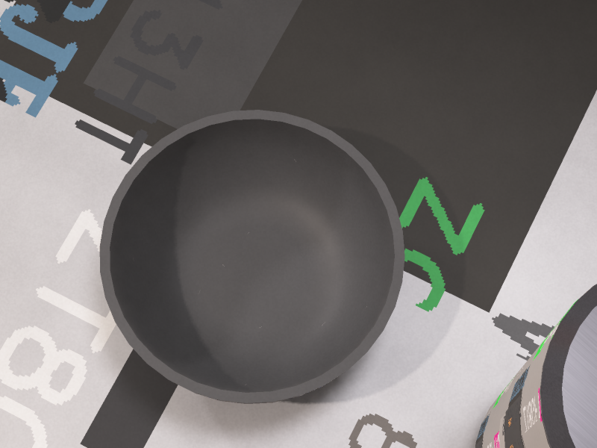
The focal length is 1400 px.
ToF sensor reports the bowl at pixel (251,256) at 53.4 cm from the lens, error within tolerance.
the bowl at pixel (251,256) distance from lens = 53.4 cm
